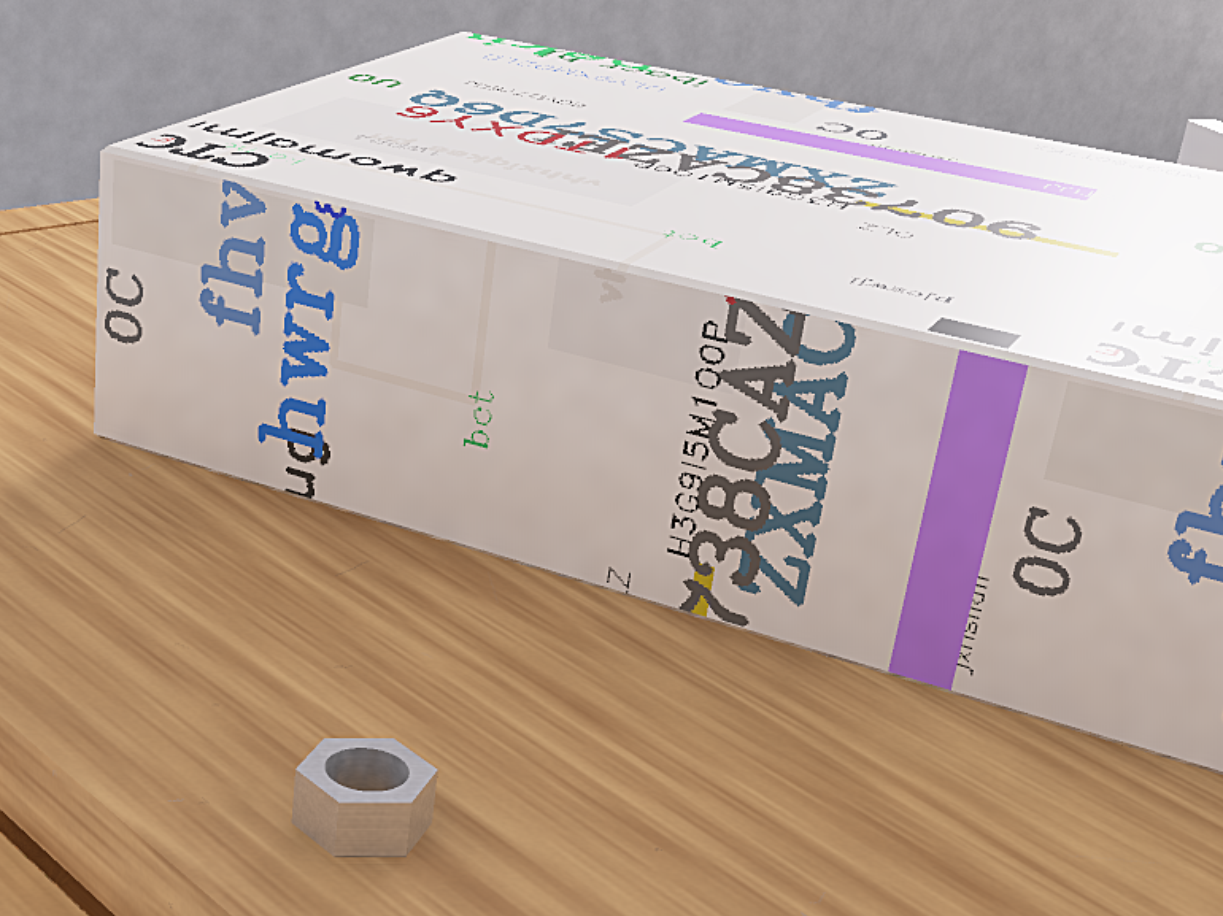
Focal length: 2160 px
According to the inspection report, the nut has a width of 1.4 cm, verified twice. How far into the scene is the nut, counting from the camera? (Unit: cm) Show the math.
True span ~ 1.4 cm (your figure)
Edges: (294, 797), (434, 797)
Span in pixels = 434 - 294 = 140 px
Distance from the camera = focal length * true span / span in pixels = 2160 * 1.4 / 140 = 21.6 cm
